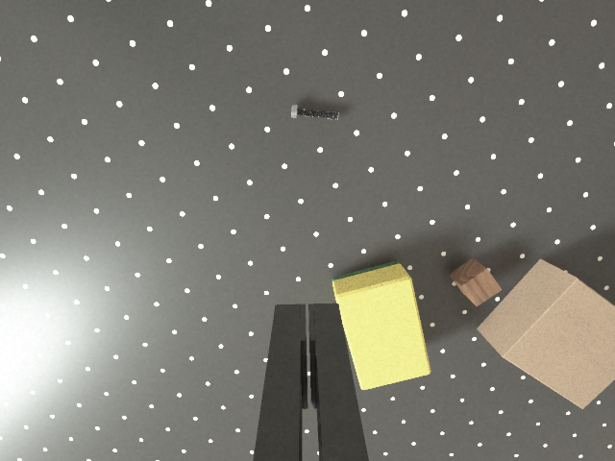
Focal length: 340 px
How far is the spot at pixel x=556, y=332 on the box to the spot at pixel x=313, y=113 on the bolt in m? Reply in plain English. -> I'd say 0.26 m.
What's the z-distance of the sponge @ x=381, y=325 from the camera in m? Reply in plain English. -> Looks like 0.272 m.
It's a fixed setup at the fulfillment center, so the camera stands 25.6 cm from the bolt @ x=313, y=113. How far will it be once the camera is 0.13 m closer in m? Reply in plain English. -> That would be 0.126 m.
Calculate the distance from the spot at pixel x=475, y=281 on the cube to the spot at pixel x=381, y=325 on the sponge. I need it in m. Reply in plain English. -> It comes to 0.085 m.
